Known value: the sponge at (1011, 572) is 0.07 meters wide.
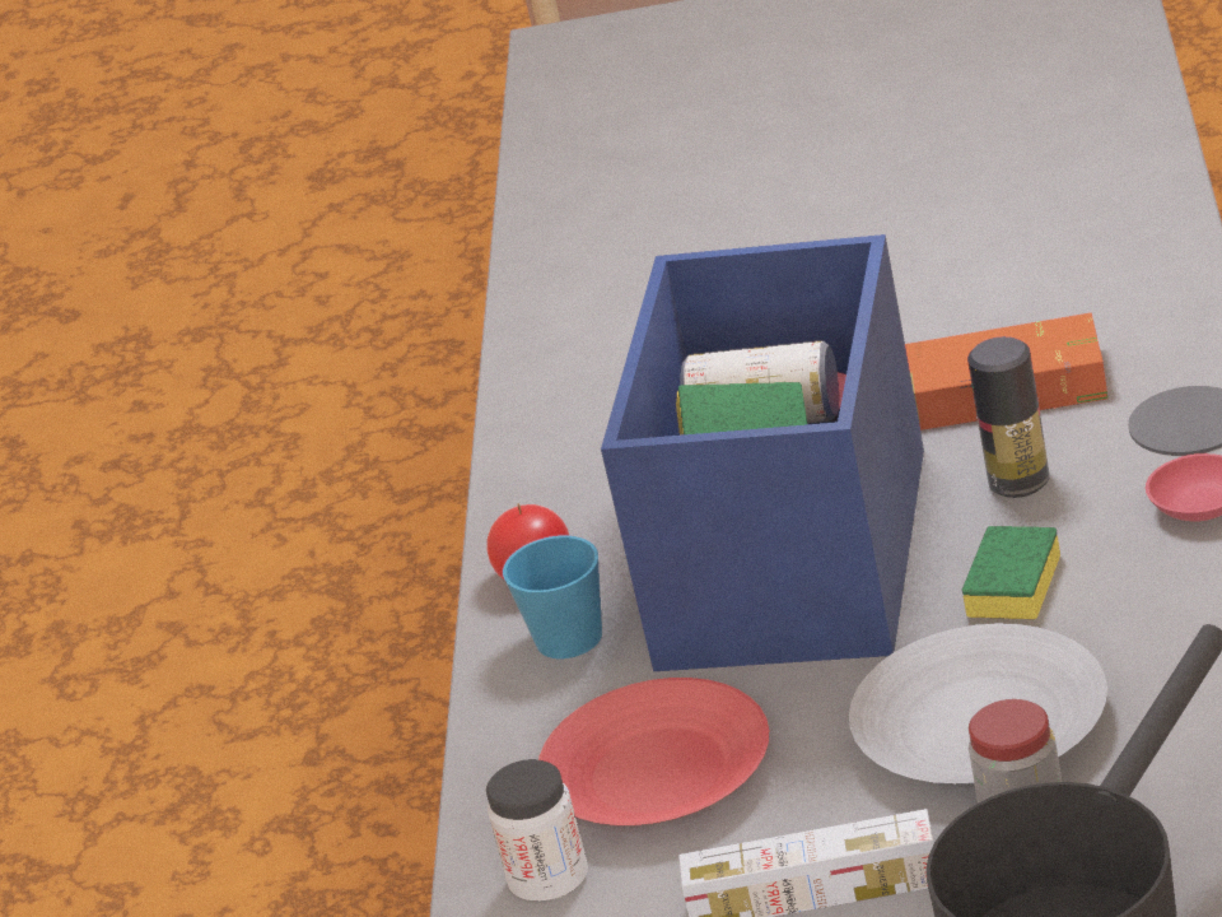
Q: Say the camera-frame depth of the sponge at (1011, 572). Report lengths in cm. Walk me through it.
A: Physical size = 7.0 cm (given)
Edge pixels: (968, 570), (1053, 574)
Apparent size = √((1053 − 968)² + (574 − 570)²) = 85 px
Focal length ≈ 3520 px
Distance from the camera = focal length × physical size / apparent size = 3520 × 7.0 / 85 = 289.9 cm
